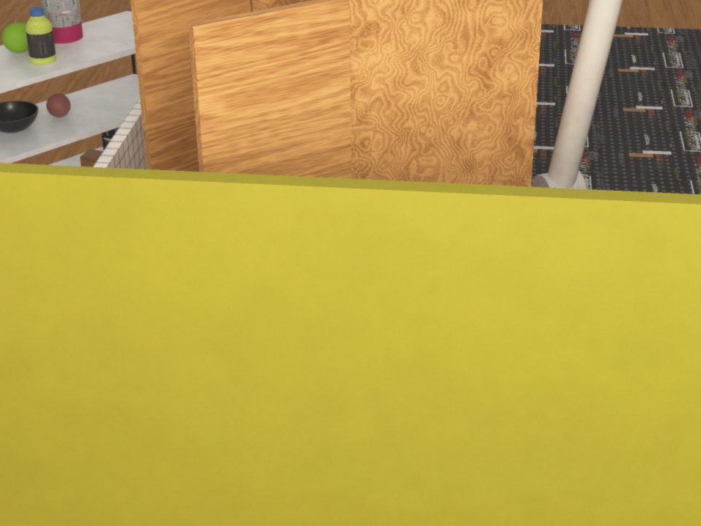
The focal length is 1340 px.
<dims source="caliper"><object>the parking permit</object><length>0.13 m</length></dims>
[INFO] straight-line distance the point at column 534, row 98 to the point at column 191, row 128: 0.54 m.
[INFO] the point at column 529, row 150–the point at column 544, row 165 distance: 0.73 m.
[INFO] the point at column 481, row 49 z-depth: 1.68 m.
